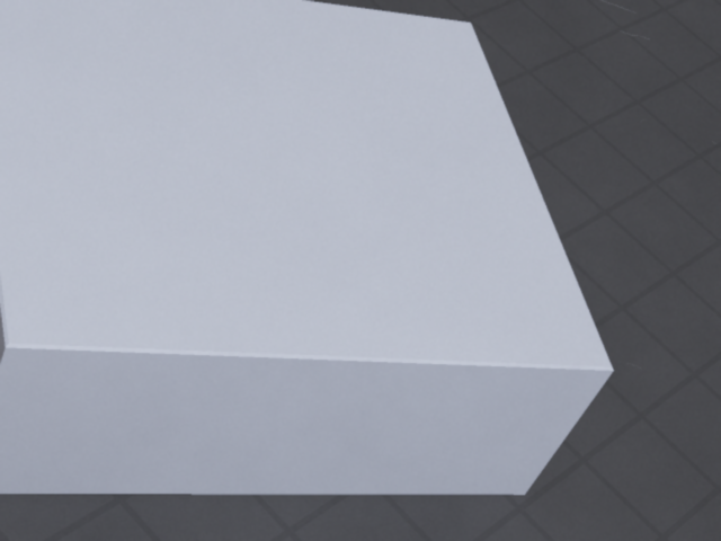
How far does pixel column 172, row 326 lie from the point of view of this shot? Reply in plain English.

The z-distance from the camera to pixel column 172, row 326 is 17.6 inches.

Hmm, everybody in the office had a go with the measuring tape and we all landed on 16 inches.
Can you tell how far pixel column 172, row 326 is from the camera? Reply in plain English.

The depth of pixel column 172, row 326 is 16 inches.

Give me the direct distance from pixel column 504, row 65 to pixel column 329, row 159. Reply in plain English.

As the crow flies, pixel column 504, row 65 to pixel column 329, row 159 is 7.6 inches.

